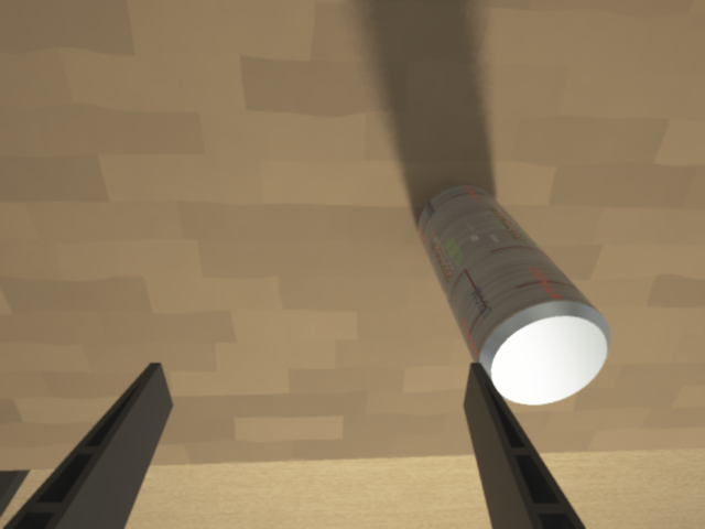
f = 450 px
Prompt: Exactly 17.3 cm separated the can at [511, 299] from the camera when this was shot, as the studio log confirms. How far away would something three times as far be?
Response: 51.9 cm

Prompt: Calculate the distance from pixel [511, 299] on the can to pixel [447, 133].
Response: around 12.6 cm

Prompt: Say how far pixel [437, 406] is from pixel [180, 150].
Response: around 27.8 cm

